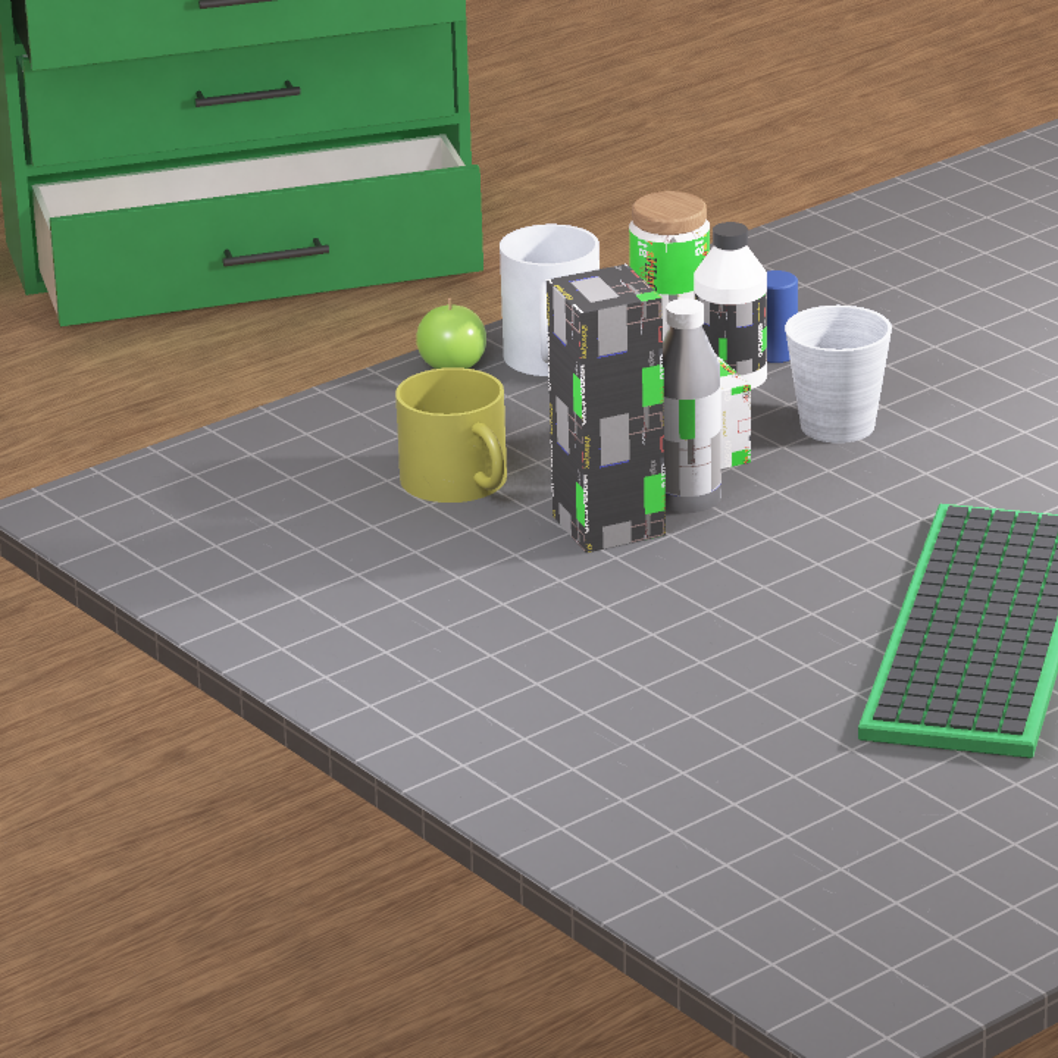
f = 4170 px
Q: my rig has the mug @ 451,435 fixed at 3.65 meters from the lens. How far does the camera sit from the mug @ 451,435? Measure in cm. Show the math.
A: Depth = 365.0 cm (given)
There's nothing to calculate: the depth is 365.0 cm.
